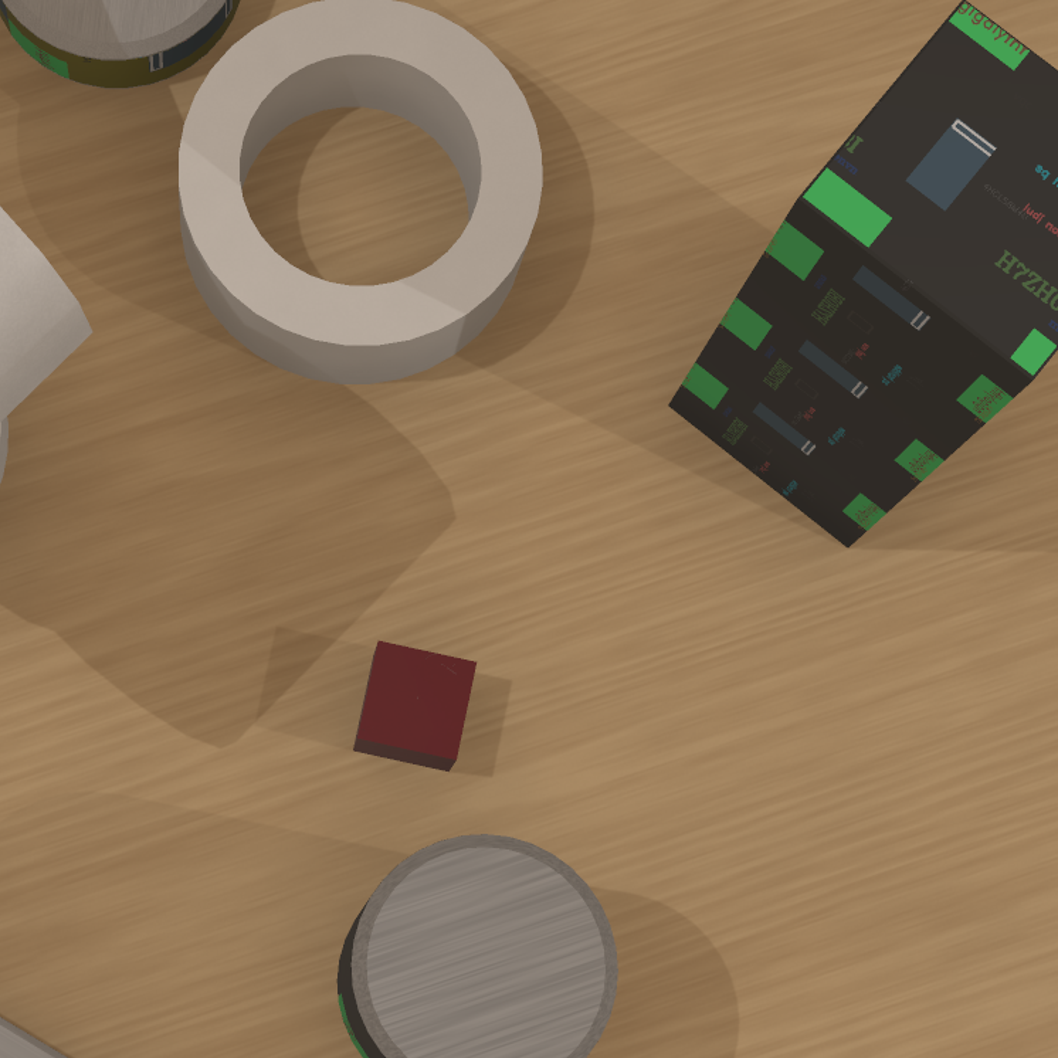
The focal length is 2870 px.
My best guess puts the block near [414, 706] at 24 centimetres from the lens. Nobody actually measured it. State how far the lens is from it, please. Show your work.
Physical size ≈ 3.1 cm
Opposite edges: (364, 695), (464, 717)
Size in the image = √((464 − 364)² + (717 − 695)²) = 102 px
Depth = focal length × physical size ÷ size in the image = 2870 × 3.1 ÷ 102 = 87.2 cm
